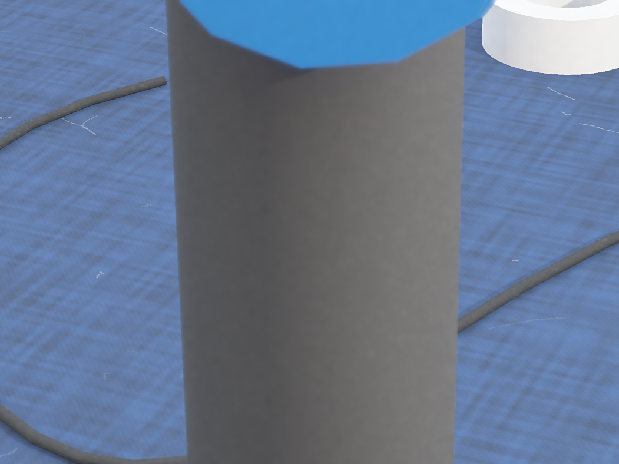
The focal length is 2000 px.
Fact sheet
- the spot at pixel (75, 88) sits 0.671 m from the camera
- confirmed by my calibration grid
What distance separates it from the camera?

You said it's 0.671 m.

